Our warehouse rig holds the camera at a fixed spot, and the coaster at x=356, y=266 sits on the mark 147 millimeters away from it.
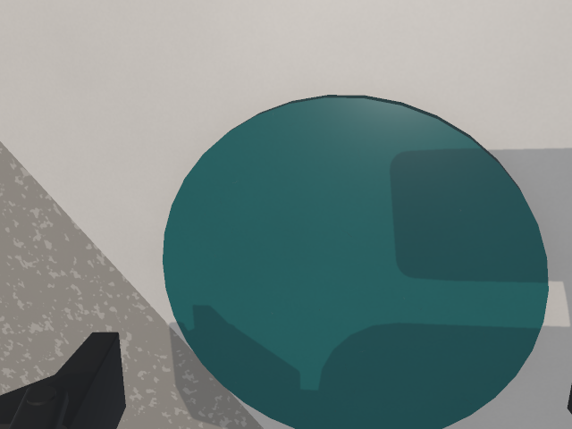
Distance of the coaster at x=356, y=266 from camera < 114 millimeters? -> no
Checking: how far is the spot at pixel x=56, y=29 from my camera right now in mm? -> 145
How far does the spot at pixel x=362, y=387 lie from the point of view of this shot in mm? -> 160
